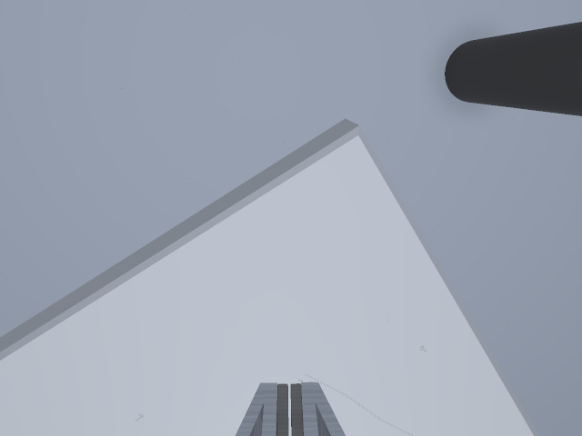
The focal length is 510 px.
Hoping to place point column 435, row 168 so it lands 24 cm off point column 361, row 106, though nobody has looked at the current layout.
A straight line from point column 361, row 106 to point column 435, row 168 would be 15 cm long.
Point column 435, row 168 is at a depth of 79 cm.
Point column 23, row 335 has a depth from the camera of 17 cm.
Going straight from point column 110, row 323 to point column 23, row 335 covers 3 cm.
